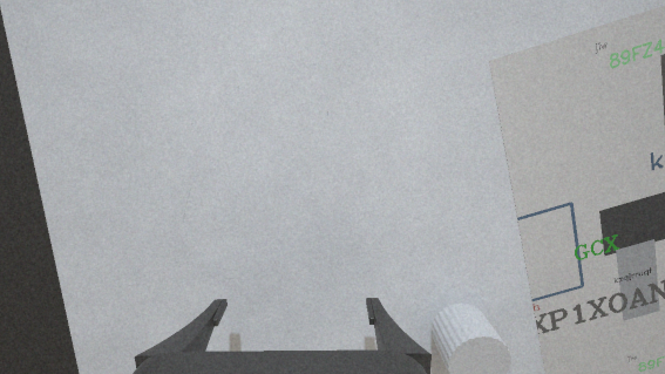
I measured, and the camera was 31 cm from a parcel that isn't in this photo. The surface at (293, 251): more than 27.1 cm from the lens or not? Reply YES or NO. NO
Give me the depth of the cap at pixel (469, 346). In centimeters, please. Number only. 18
